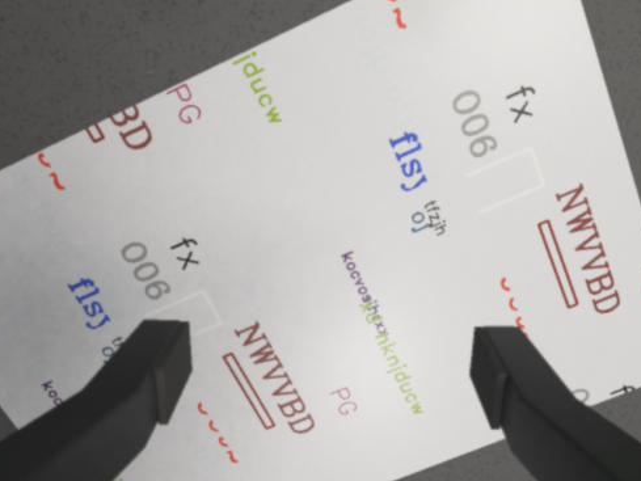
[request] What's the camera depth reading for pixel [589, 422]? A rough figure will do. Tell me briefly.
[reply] Roughly 9 cm.
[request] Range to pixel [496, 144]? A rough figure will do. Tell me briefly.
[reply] Close to 22 cm.
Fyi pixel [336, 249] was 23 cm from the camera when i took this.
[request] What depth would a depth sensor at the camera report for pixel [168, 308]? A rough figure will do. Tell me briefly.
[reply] The depth is 24 cm.
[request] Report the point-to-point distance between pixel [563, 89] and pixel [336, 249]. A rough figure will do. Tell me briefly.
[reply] Straight line: 11 cm.
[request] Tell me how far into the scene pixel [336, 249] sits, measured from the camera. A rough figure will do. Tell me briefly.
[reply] That's 23 cm.
